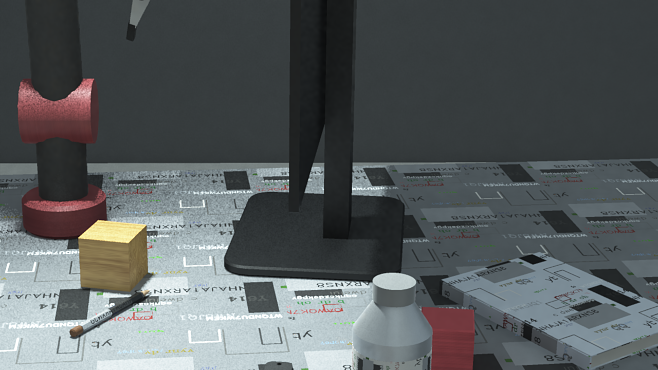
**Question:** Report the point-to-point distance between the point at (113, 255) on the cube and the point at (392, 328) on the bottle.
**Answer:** Somewhere around 36.2 centimetres.

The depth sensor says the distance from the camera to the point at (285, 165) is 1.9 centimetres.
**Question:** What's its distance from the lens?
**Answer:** I think there's been a mix-up: it looks like 378.1 centimetres, not 1.9 centimetres.

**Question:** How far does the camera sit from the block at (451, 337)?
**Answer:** Its depth is about 96.1 centimetres.

